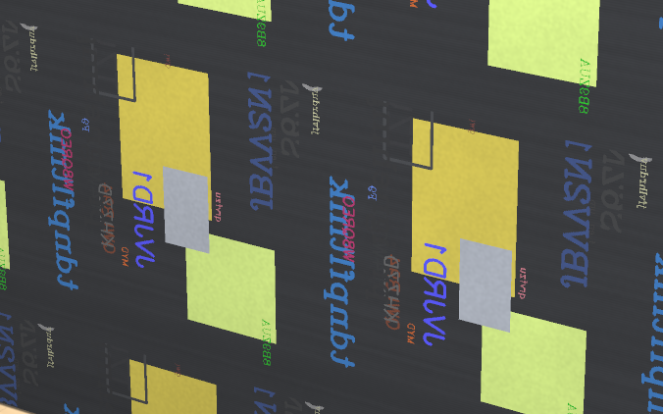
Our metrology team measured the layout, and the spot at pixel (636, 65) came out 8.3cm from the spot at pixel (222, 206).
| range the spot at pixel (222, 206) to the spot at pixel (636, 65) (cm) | 8.3 |
